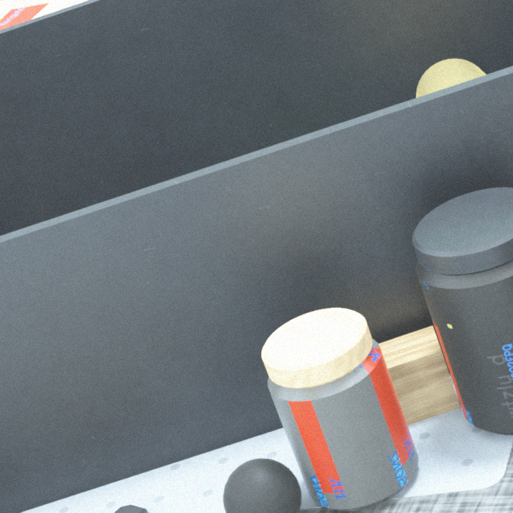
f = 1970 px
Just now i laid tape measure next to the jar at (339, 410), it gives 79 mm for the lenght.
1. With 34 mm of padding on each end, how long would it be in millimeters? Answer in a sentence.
Going by the figure you gave, it's 147 mm.
